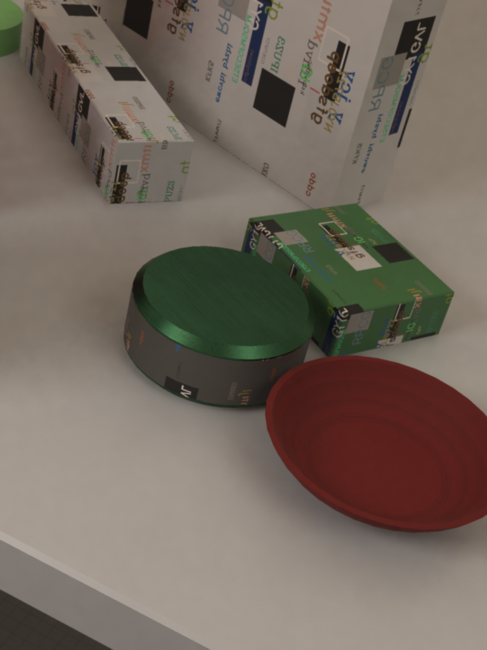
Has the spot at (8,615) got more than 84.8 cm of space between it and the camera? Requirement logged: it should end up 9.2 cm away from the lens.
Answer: yes
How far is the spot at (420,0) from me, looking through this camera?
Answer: 61.5 cm
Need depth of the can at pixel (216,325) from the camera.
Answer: 50.5 cm
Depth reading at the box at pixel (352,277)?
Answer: 57.3 cm
